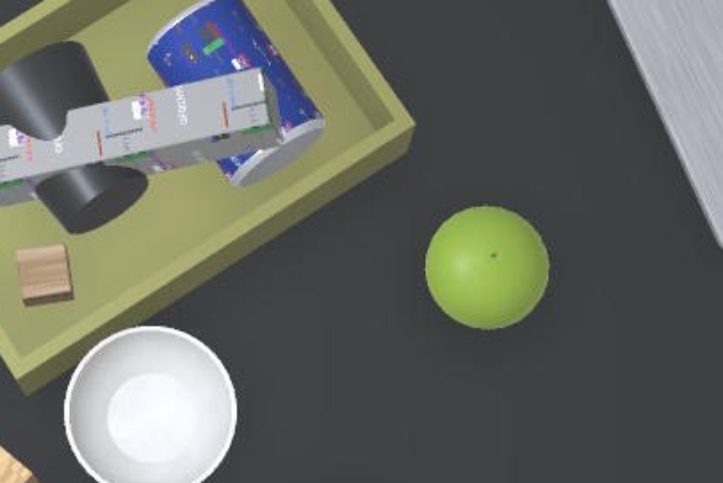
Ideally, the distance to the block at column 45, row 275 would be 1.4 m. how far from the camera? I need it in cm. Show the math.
Physical size ~ 3.2 cm
Edge pixels: (20, 278), (70, 271)
Size in the image = sqrt((70 - 20)**2 + (278 - 271)**2) = 50 px
Focal length ~ 2220 px
Depth = focal length * physical size / size in the image = 2220 * 3.2 / 50 = 142.1 cm
